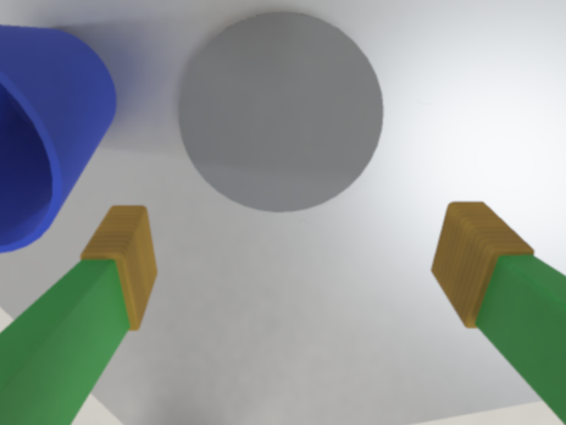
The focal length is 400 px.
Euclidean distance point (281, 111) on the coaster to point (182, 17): 6 centimeters
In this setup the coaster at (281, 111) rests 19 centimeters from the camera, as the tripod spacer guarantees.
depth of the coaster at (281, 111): 19 centimeters
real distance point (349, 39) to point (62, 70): 12 centimeters
